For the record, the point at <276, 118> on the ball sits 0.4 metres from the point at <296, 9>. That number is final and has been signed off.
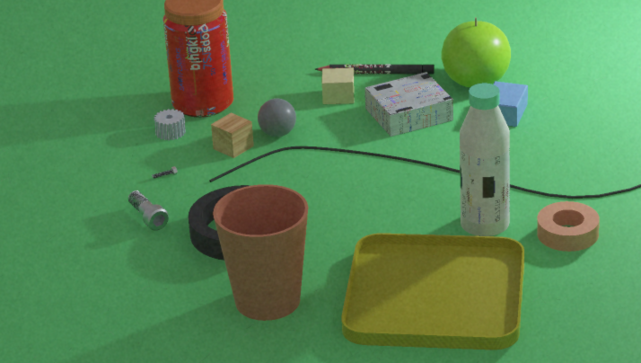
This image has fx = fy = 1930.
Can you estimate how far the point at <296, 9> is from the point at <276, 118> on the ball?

0.4 metres

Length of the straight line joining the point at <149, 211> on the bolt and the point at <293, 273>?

0.3 metres

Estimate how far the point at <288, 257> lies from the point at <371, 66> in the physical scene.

0.6 metres

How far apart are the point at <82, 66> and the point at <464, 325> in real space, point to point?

0.9 metres

